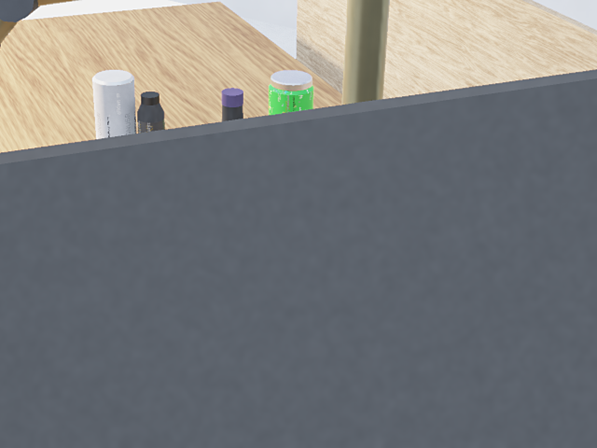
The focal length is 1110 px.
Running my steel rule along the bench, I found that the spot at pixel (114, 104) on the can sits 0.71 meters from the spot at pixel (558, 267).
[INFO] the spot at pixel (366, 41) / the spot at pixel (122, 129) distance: 0.56 meters.
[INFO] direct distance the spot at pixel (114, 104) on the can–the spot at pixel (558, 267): 0.71 meters.
